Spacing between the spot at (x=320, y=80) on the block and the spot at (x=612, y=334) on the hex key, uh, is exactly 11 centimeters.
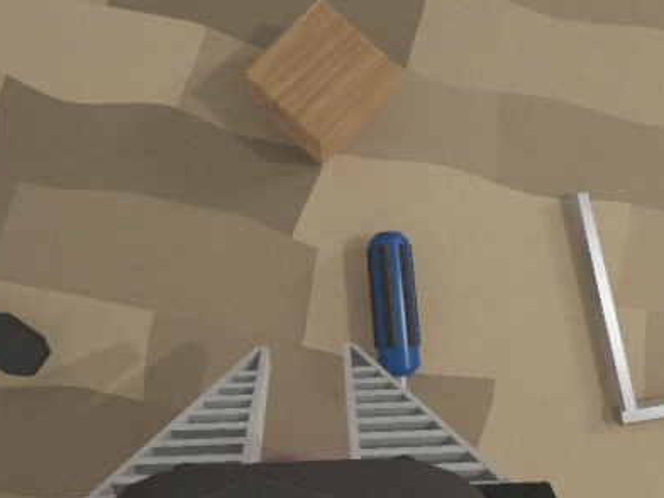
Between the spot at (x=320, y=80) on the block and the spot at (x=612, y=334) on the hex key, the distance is 11 centimeters.
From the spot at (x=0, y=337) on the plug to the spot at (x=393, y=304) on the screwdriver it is 11.1 centimeters.
